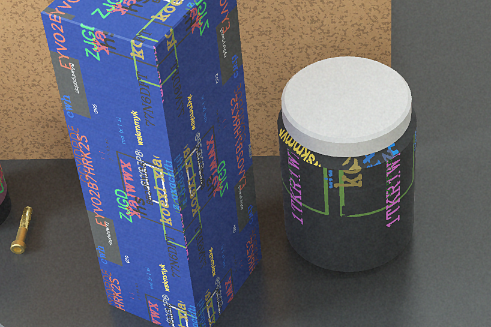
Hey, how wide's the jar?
Around 80 millimeters
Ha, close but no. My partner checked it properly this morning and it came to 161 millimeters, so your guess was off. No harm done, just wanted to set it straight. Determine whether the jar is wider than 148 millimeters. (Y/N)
Y
